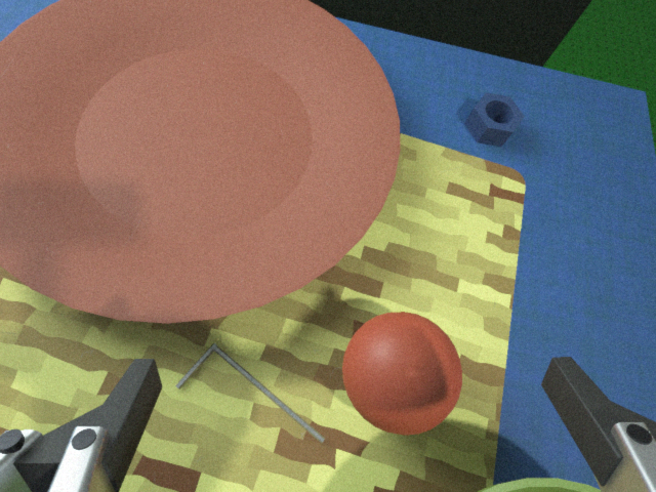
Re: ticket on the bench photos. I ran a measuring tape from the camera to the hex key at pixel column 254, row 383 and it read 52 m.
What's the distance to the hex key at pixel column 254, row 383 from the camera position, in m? I think there's been a mix-up: it looks like 0.211 m, not 52 m.
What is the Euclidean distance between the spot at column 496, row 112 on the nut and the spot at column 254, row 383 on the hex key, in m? about 0.252 m
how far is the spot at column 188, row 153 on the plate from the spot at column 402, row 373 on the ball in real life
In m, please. about 0.189 m
